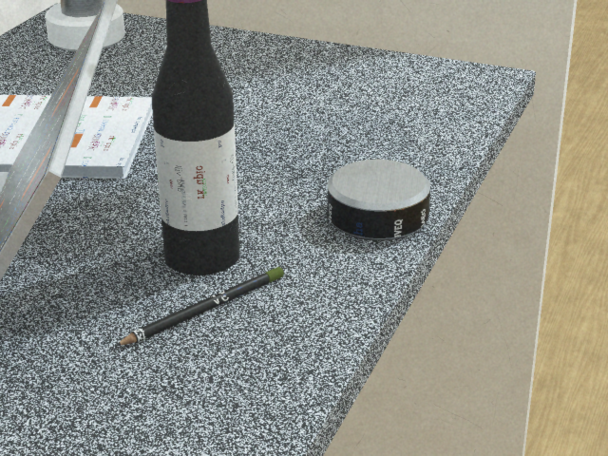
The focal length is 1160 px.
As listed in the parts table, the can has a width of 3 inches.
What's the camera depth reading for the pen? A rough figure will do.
It's 30 inches away.

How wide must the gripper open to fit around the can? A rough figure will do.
3 inches

